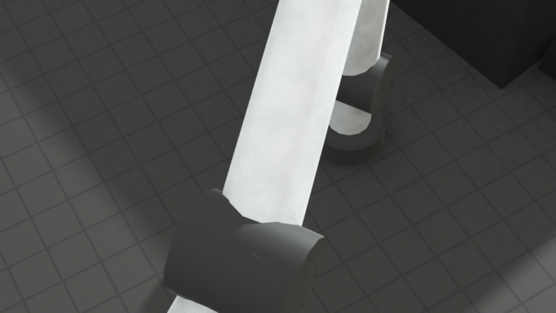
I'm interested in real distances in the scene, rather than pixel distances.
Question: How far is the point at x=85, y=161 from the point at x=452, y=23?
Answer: 0.43 metres

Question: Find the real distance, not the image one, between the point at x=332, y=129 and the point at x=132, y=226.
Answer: 0.229 metres

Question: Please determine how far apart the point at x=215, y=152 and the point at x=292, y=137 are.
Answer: 0.504 metres

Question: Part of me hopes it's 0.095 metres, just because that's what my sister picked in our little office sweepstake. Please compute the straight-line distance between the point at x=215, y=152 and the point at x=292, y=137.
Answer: 0.504 metres

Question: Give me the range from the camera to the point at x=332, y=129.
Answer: 0.962 metres

